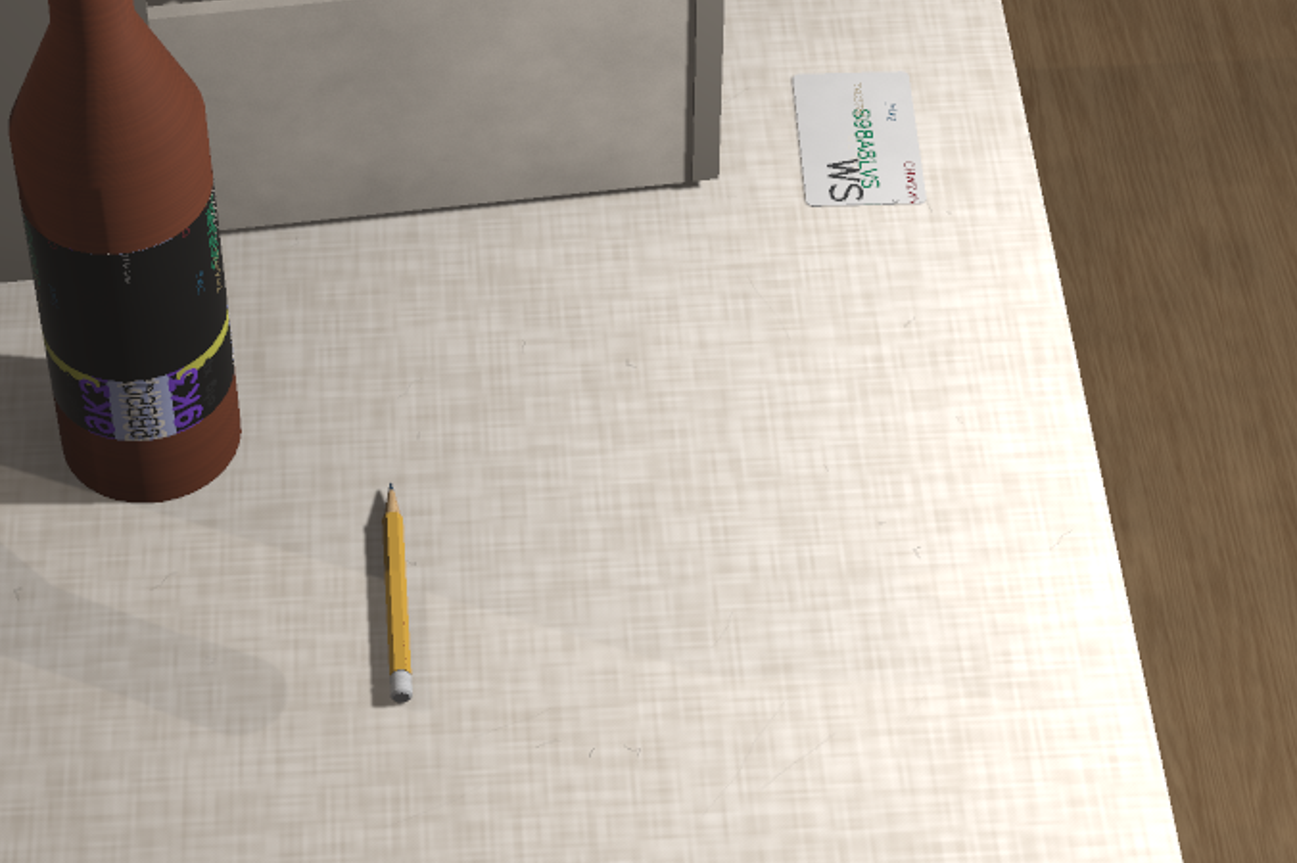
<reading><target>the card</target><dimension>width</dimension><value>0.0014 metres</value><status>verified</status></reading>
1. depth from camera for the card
Looks like 1.59 metres.
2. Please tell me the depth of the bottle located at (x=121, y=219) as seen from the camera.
About 1.33 metres.
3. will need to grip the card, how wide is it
I think there's been a mix-up: it looks like 0.05 metres, not 0.0014 metres.
